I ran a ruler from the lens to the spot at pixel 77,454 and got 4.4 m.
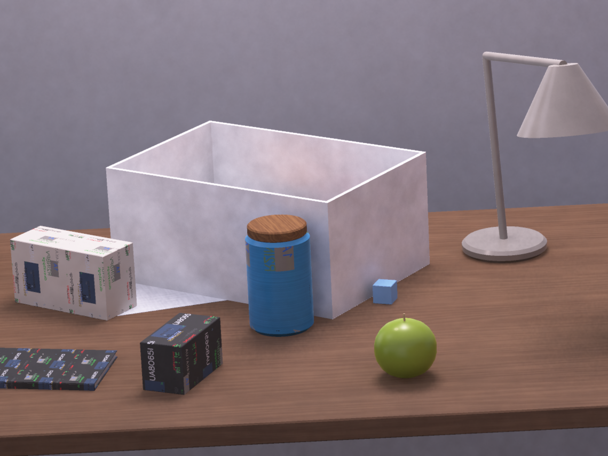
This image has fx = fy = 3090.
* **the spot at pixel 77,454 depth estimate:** 4.4 m
